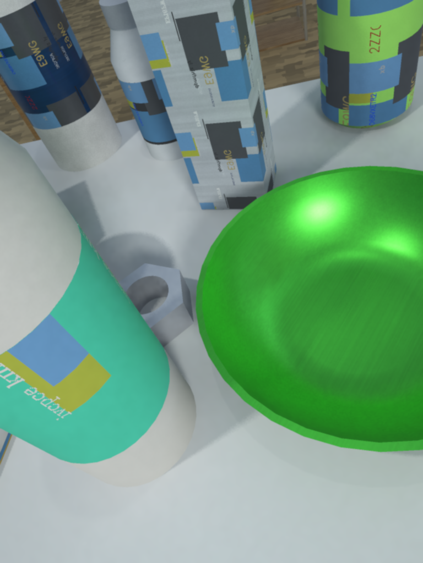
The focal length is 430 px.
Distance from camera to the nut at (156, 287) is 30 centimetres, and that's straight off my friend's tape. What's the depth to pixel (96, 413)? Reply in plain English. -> The depth of pixel (96, 413) is 16.6 centimetres.
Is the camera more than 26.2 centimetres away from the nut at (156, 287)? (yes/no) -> yes
